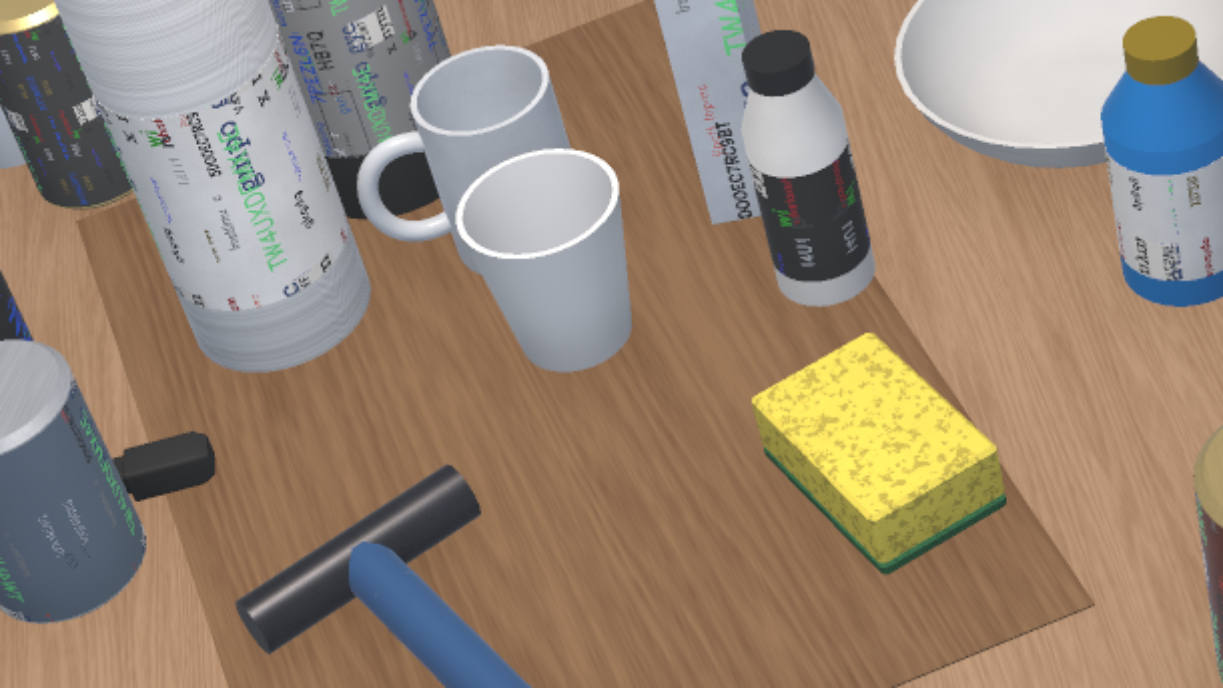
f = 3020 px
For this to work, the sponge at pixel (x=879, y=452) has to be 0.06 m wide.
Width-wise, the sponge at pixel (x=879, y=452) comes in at 0.07 m.
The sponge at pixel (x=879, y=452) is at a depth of 1.24 m.
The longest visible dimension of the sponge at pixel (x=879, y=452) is 0.1 m.
